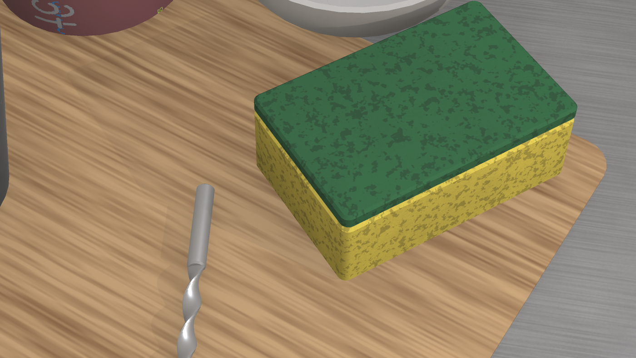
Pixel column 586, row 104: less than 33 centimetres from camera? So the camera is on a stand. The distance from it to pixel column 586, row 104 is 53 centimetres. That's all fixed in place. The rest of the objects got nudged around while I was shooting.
Nope.
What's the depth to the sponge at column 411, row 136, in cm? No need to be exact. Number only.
47
